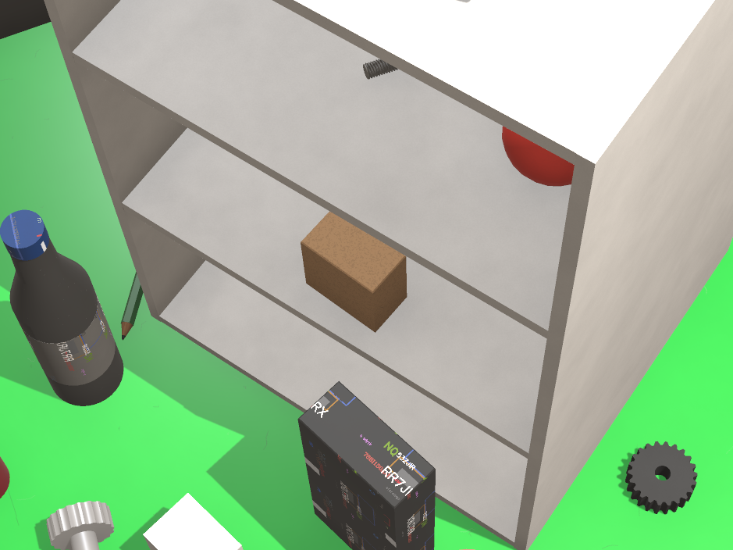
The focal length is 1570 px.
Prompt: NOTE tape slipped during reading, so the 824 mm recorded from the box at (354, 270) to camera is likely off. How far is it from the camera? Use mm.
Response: 1014 mm, roughly.

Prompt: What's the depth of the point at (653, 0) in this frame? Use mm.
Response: The camera is 737 mm from the point at (653, 0).

